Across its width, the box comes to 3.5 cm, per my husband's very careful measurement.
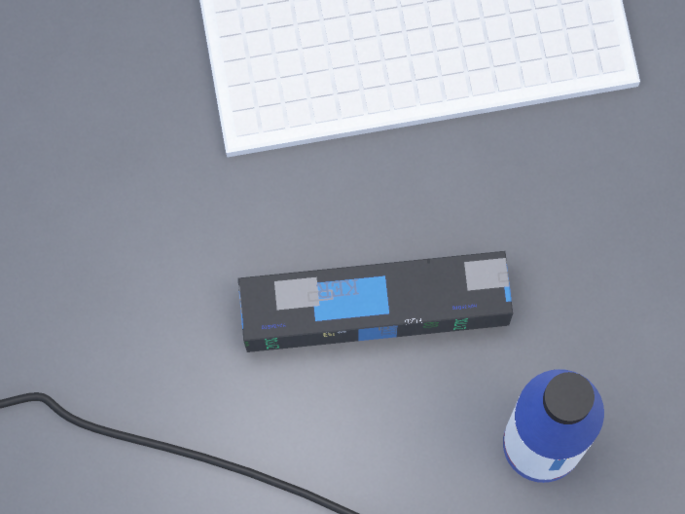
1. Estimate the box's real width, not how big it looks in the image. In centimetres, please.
3.5
